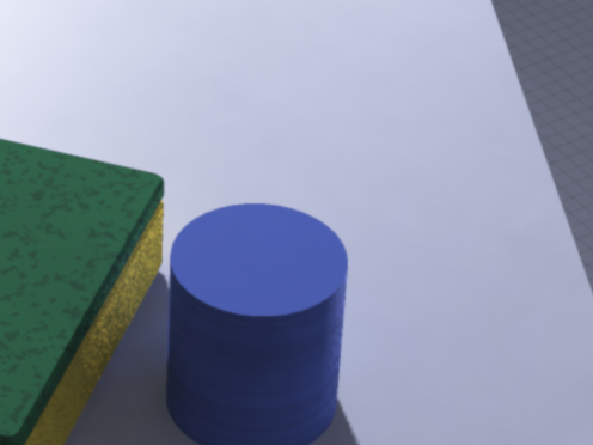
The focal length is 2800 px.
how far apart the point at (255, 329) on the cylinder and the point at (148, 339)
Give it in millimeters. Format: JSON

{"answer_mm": 63}

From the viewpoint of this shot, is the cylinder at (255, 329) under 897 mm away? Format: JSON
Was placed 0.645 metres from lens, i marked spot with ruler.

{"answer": true}

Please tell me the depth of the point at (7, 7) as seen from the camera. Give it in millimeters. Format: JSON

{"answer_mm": 814}

